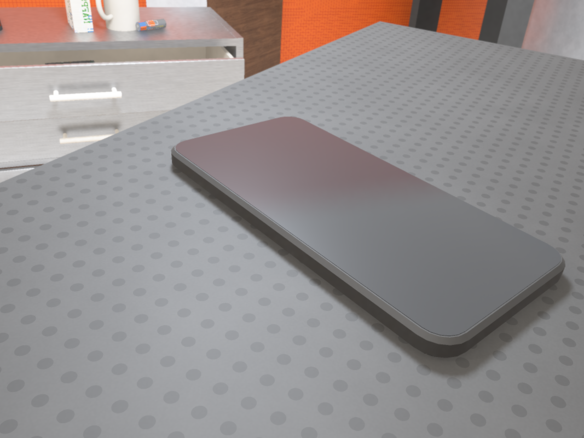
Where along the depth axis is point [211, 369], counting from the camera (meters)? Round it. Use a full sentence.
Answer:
The distance between the lens and point [211, 369] is 0.15 m.
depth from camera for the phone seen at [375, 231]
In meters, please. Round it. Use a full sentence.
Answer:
The camera sees the phone seen at [375, 231] at a depth of 0.2 m.
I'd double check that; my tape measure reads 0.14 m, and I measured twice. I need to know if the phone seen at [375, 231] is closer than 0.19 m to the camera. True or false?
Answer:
true
